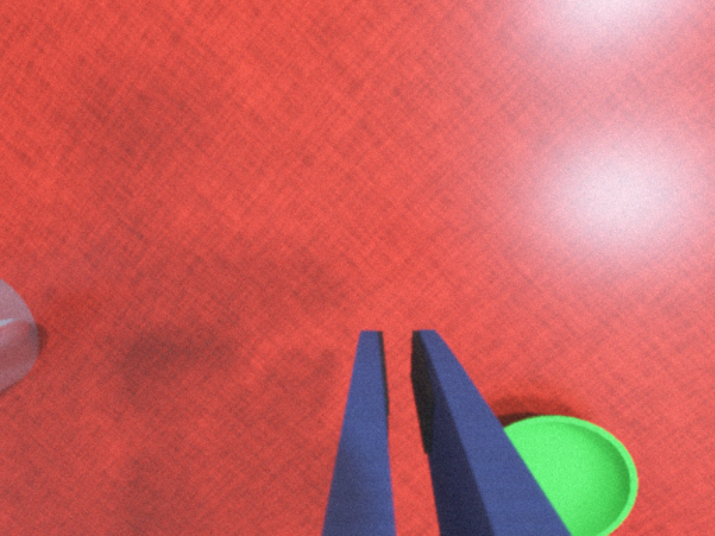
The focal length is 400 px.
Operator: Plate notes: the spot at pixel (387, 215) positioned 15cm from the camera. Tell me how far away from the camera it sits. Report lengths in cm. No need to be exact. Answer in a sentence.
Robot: The stated value is 15cm.
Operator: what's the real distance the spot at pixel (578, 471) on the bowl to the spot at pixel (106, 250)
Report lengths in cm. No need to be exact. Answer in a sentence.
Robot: It comes to 21cm.
